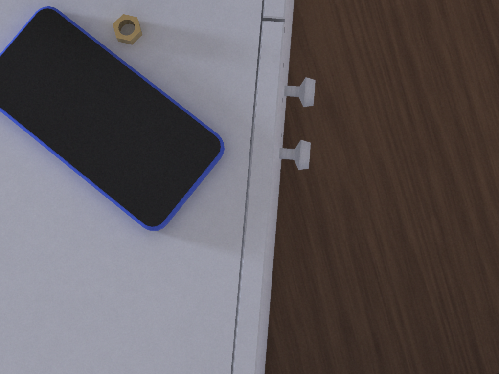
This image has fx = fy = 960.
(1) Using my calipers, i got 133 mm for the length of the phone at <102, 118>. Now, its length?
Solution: 133 mm
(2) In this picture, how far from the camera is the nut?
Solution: about 534 mm
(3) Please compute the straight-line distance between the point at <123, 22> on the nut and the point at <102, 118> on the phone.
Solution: about 56 mm
